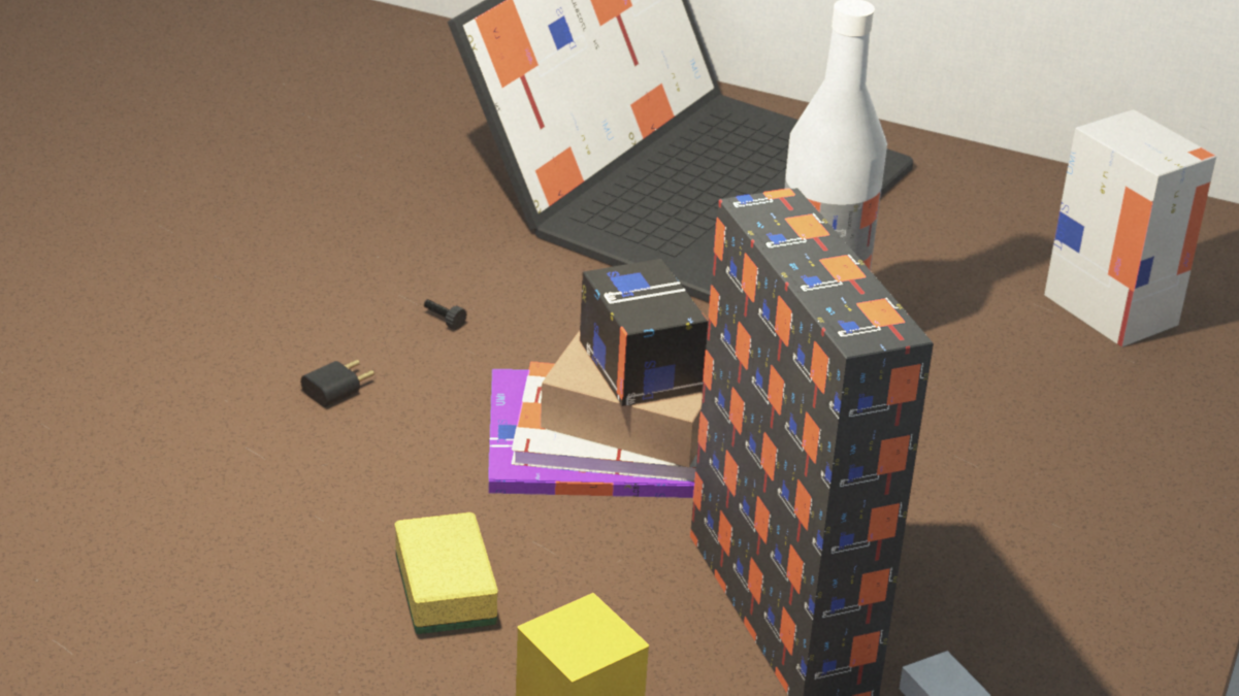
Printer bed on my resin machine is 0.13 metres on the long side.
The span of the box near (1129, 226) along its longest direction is 0.18 metres.
